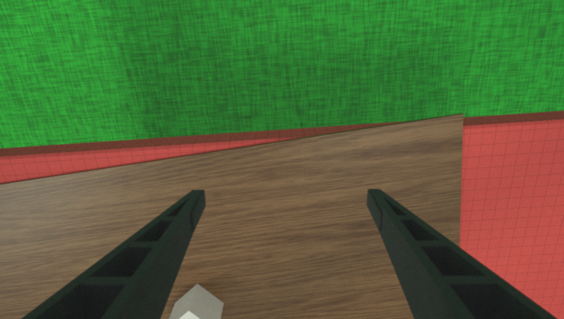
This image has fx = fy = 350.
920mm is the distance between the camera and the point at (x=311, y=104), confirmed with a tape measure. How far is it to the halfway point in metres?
0.46
